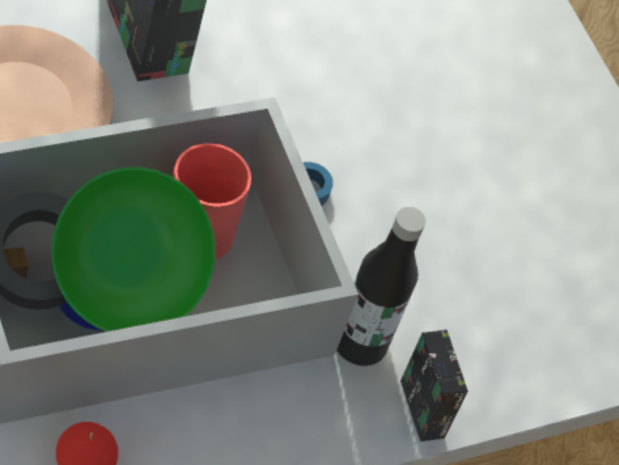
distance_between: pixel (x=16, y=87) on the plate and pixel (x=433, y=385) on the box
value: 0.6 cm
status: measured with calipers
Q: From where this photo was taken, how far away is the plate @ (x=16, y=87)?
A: Approximately 2.5 metres.
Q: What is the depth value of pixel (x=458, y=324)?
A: Around 2.44 metres.
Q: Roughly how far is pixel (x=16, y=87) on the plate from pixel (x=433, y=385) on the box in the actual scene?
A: About 0.6 metres, going by the photo. Is 0.6 cm a typo?
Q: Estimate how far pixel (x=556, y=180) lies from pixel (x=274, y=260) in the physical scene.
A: ~0.37 metres
